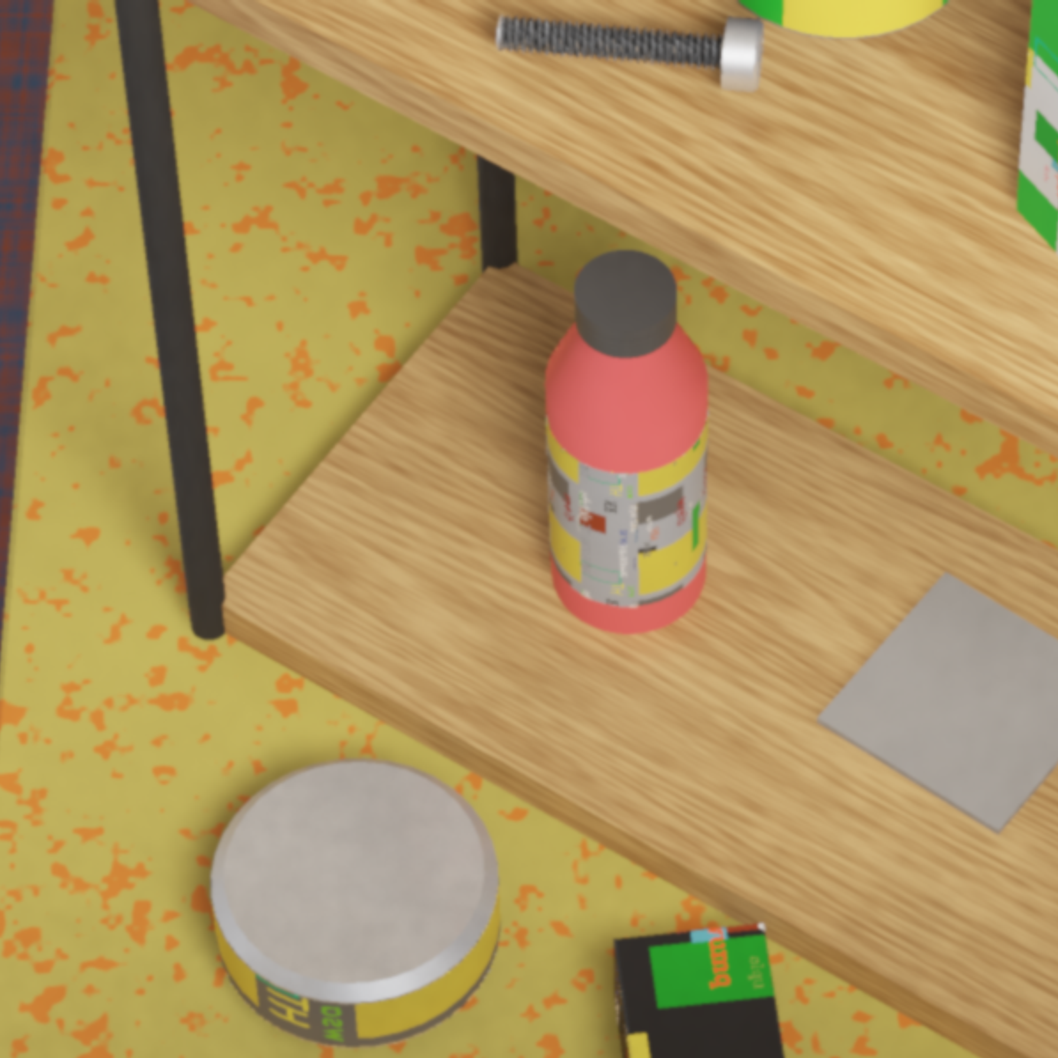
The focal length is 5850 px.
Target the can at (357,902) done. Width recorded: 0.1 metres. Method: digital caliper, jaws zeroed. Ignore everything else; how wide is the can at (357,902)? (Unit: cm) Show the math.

Physical size ≈ 10.0 cm (given)
Answer: 10.0 cm
